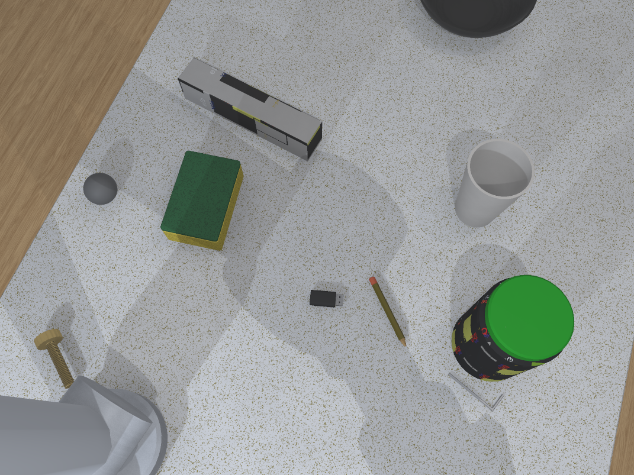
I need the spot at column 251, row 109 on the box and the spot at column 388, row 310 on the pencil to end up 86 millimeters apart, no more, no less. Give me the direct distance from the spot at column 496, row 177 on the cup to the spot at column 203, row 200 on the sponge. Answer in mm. Approximately 354 millimeters.
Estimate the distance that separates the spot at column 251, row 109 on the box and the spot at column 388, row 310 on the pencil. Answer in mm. Approximately 303 millimeters.
